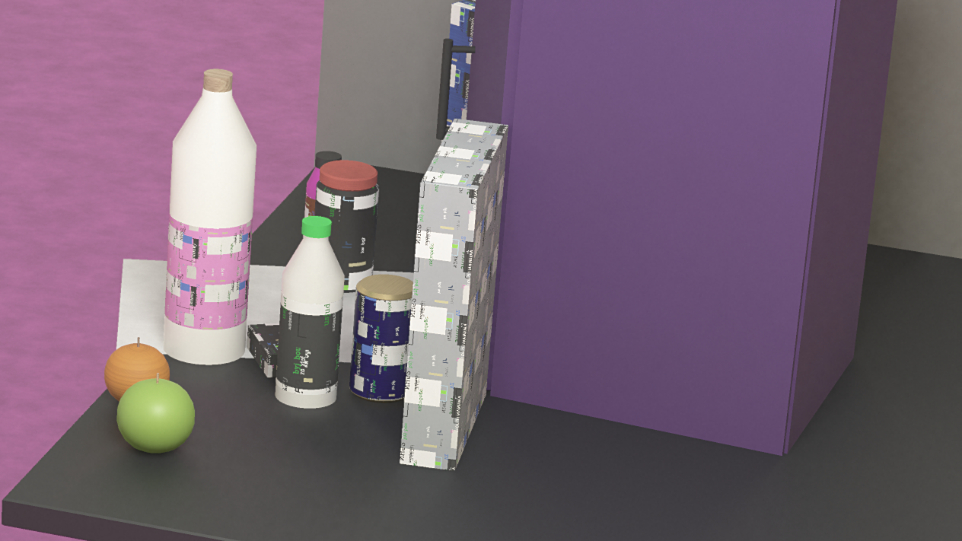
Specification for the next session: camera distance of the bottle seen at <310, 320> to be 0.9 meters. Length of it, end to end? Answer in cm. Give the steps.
Depth ≈ 374.4 cm
Opposite edges: (305, 407), (317, 216)
Span in pixels = √((317 - 305)² + (407 - 216)²) = 191 px
Focal length ≈ 3630 px
Actual span = depth × span in pixels / focal length = 374.4 × 191 / 3630 = 19.7 cm
